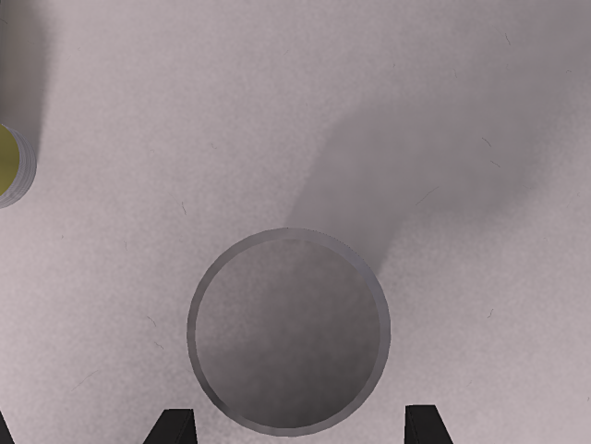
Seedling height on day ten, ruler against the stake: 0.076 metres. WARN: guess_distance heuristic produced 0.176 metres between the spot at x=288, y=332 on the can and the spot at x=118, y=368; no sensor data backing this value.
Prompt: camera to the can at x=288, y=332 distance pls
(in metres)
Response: 0.13 metres

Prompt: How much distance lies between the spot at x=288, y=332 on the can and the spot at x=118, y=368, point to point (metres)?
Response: 0.17 metres

